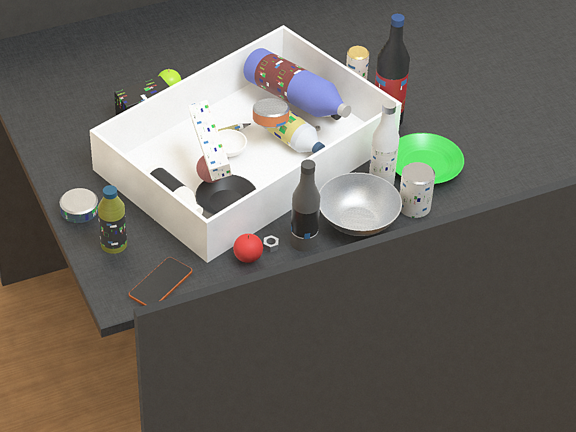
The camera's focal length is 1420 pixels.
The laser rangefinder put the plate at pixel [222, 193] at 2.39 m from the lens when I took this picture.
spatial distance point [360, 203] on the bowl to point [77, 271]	0.48 m
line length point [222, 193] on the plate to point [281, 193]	0.12 m
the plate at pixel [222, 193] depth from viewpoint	2.39 m
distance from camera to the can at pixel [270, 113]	2.42 m
